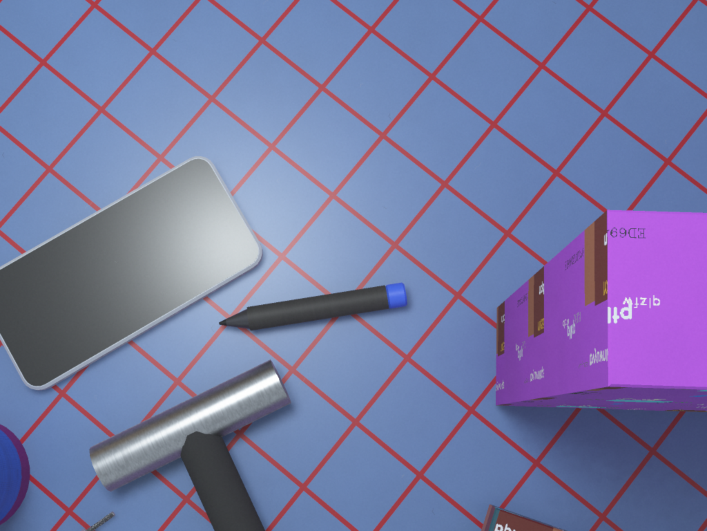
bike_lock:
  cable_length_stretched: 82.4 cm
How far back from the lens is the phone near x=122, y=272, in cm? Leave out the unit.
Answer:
59.9
